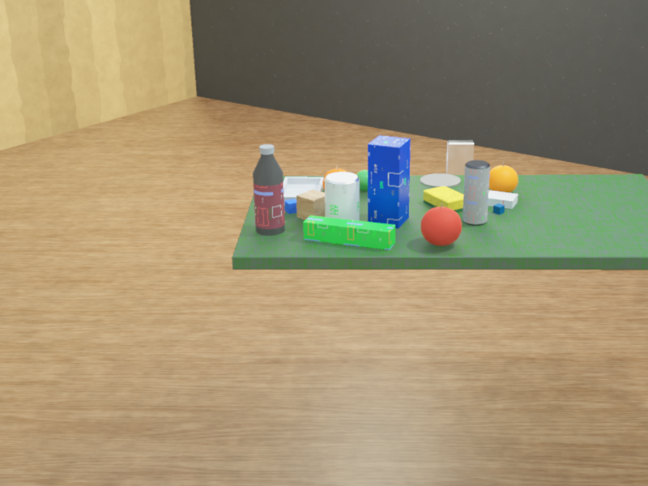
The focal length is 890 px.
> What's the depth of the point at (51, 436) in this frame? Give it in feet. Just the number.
7.7
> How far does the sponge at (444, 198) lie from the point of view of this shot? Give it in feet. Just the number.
6.5
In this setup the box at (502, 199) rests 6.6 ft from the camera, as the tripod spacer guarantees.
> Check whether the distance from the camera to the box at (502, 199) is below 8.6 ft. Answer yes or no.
yes
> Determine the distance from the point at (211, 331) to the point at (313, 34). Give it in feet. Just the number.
9.1
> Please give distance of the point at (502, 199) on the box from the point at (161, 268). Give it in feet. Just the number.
5.6
